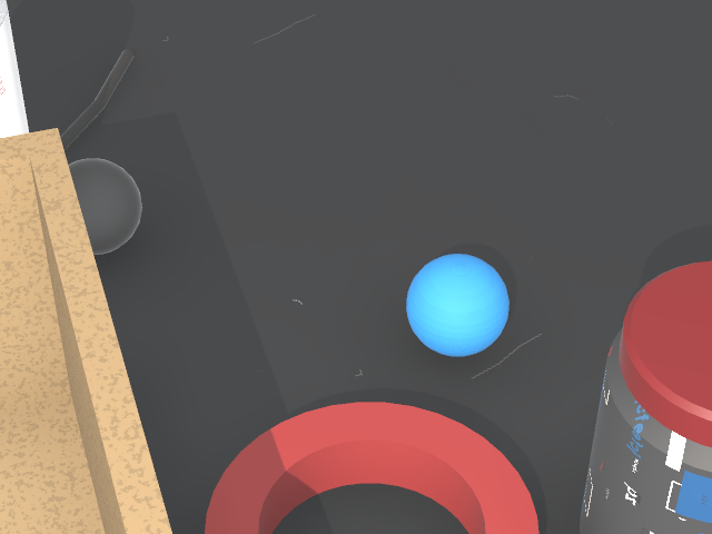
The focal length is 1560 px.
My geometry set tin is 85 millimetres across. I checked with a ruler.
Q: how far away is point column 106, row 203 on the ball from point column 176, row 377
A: About 79 millimetres.
